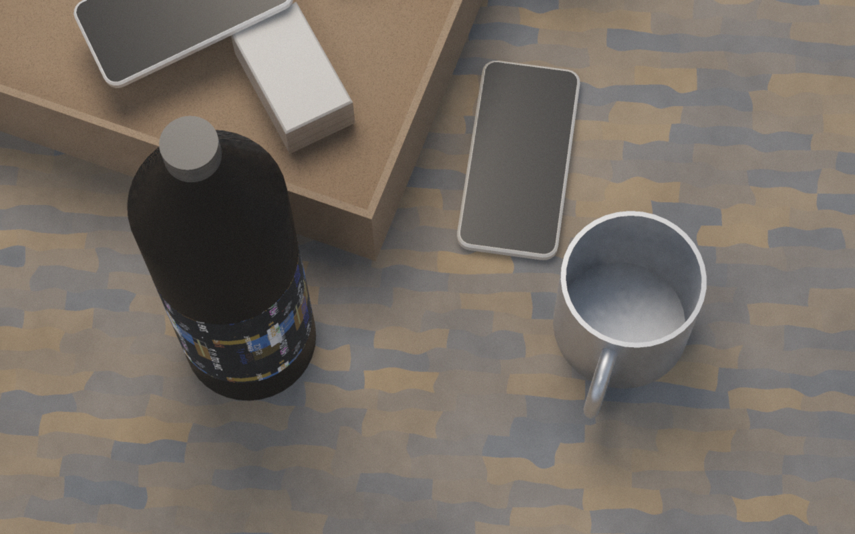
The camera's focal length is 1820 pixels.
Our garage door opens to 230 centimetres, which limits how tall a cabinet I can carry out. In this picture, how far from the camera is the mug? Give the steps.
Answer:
Real size ≈ 10.9 cm
Edge pixels: (554, 334), (705, 275)
Apparent size = √((705 − 554)² + (334 − 275)²) = 162 px
Depth = focal length × real size ÷ apparent size = 1820 × 10.9 ÷ 162 = 122.5 cm
